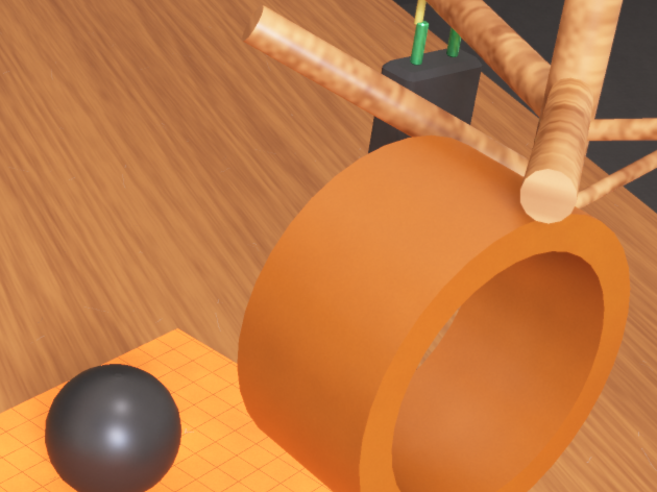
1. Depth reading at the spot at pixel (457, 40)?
54 centimetres
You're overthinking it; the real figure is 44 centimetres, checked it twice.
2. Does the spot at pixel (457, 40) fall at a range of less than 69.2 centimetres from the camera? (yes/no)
yes
